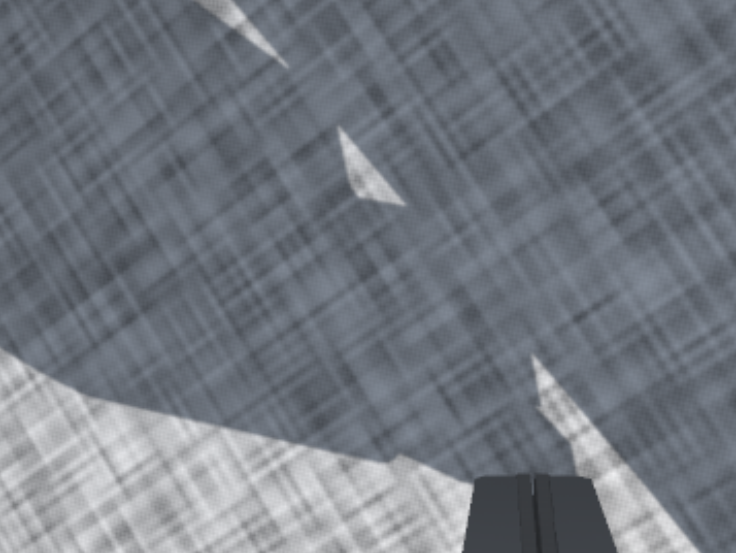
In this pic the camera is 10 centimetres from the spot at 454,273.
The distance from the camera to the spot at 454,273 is 10 centimetres.
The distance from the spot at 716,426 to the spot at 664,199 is 3 centimetres.
